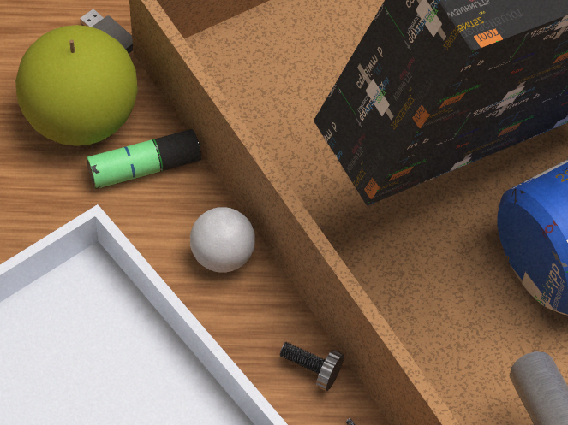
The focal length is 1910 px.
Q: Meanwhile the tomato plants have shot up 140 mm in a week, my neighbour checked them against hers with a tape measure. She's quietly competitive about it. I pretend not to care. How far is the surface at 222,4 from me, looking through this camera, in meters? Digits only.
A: 1.262
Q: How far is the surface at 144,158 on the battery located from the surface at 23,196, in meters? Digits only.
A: 0.08
